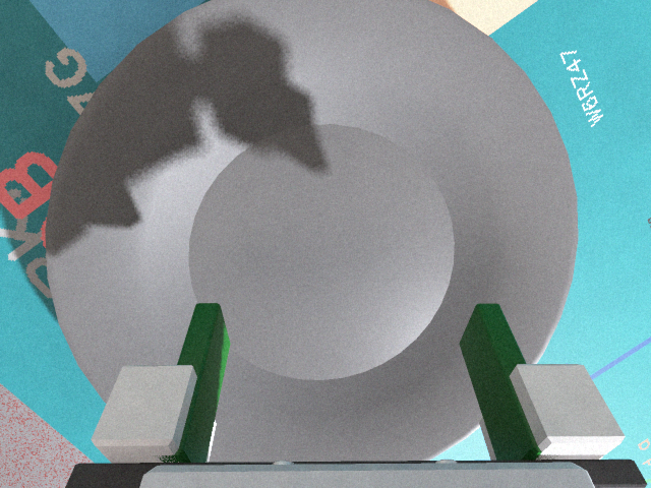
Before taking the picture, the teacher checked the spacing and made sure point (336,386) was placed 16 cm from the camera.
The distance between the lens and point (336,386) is 16 cm.
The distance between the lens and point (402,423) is 16 cm.
